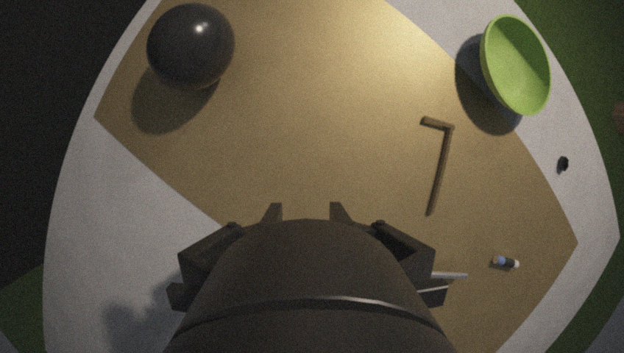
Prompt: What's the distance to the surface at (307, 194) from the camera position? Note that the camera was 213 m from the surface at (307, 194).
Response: 213 m can't be right. It looks like about 213 mm.

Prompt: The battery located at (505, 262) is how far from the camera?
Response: around 225 mm

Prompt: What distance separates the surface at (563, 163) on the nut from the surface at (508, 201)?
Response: around 106 mm

